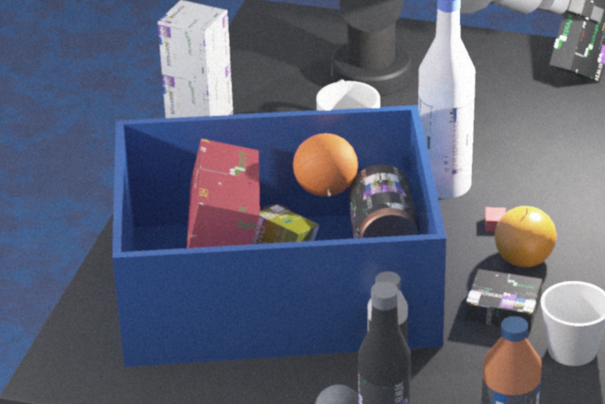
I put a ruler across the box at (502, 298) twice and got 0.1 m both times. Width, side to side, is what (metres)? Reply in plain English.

The physical width of the box at (502, 298) comes out to 0.1 m.

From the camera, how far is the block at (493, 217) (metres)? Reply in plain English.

The block at (493, 217) is at a depth of 2.82 m.

